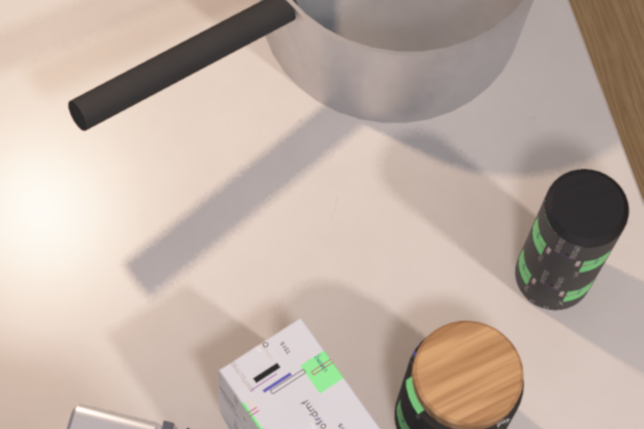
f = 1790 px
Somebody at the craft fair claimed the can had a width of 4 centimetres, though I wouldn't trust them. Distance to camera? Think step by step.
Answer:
Physical span ~ 5.1 cm
Opposite edges: (534, 221), (606, 257)
Apparent span = sqrt((606 - 534)**2 + (257 - 221)**2) = 80 px
Distance = focal length * physical span / apparent span = 1790 * 5.1 / 80 = 114.1 cm
